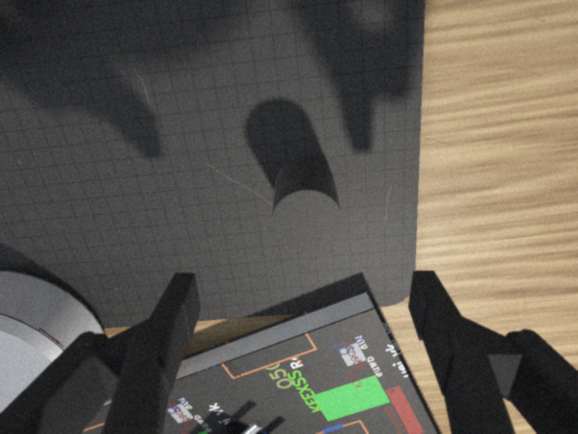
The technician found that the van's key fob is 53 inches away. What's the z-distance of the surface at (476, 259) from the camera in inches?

8

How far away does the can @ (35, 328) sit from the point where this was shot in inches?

7

